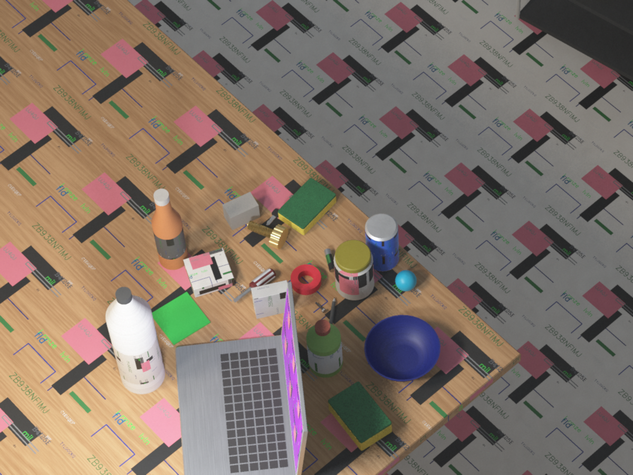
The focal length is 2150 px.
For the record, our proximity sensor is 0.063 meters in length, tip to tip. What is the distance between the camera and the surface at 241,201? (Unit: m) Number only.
4.42
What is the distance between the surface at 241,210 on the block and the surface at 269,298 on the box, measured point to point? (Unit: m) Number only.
0.23
